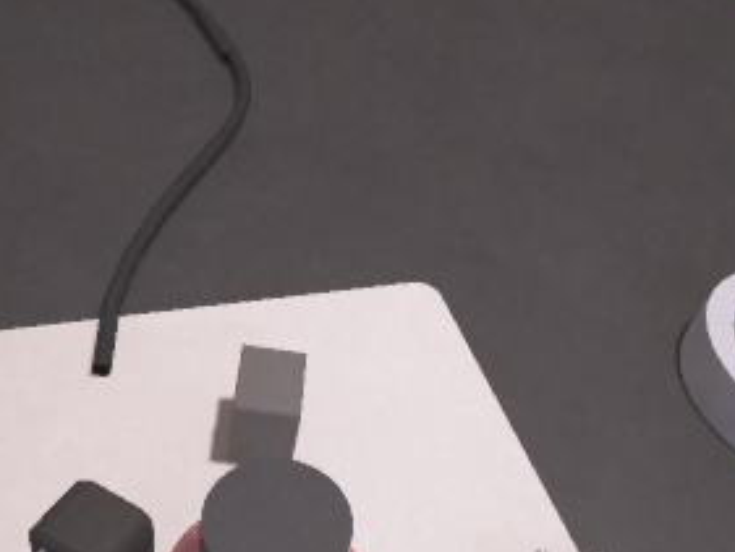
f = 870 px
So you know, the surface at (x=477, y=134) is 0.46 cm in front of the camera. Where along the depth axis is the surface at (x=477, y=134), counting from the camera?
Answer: I think there's been a mix-up: it looks like 0.457 metres, not 0.46 cm.
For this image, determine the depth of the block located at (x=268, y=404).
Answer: ~0.268 metres.
